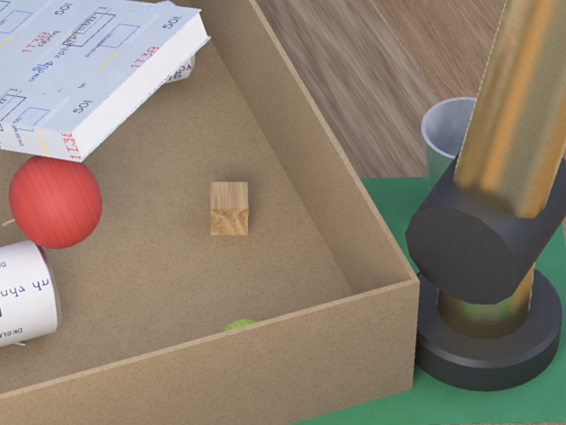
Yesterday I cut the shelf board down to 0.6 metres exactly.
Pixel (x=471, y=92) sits 4 metres from the camera.
